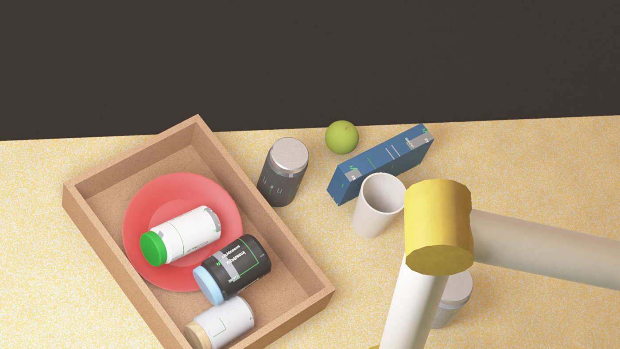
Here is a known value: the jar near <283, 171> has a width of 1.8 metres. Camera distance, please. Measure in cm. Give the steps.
1.8 metres can't be right, so I'll go by the picture.
True size ≈ 6.7 cm
Edge pixels: (263, 165), (302, 179)
Apparent size = √((302 - 263)² + (179 - 165)²) = 41 px
Focal length ≈ 1180 px
Distance = focal length · true size / apparent size = 1180 · 6.7 / 41 = 192.8 cm
